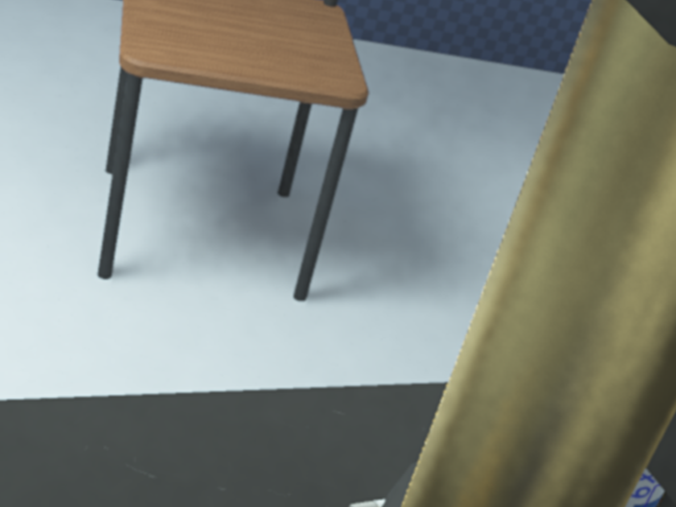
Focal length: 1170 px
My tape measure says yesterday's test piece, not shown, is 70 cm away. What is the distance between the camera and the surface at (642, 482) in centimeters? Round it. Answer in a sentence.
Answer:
The depth at the surface at (642, 482) is 63 cm.
